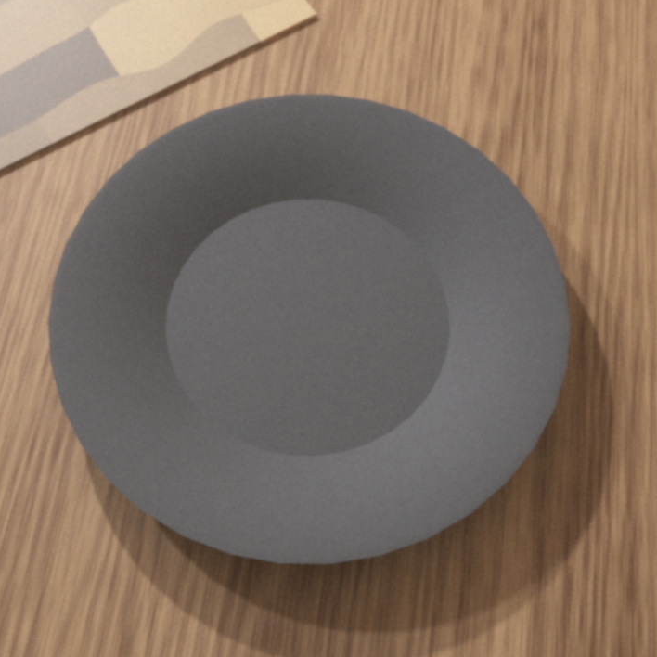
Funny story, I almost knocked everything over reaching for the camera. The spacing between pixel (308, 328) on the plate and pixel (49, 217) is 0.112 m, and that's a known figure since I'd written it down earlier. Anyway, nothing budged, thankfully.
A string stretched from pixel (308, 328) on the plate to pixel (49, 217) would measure 0.112 m.
